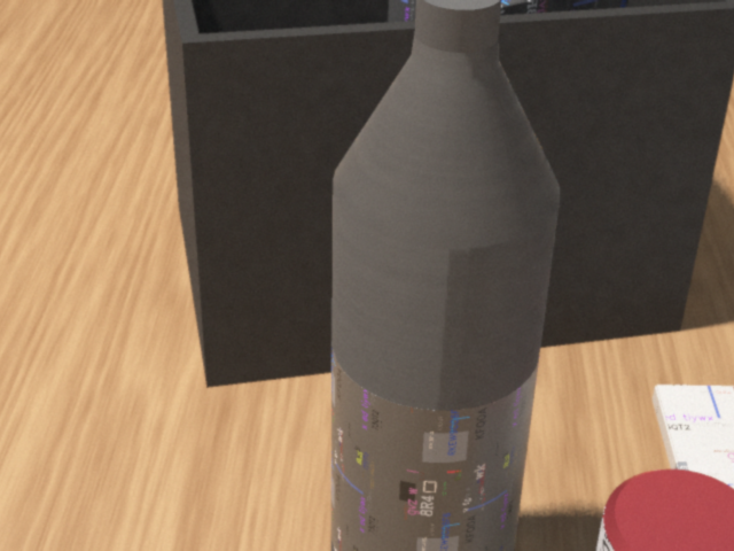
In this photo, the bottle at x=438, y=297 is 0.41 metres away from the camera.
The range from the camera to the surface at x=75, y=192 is 0.81 metres.
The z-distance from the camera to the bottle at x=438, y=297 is 0.41 metres.
